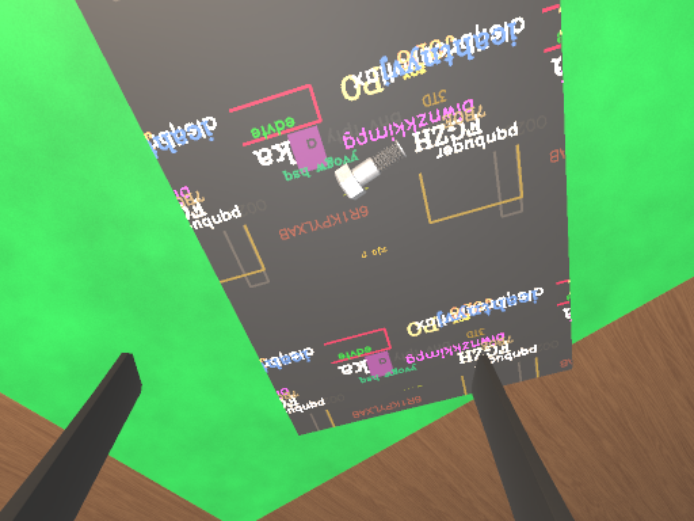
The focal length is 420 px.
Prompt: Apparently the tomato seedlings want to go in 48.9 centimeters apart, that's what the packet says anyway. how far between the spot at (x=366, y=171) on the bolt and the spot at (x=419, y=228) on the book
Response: 3.9 centimeters

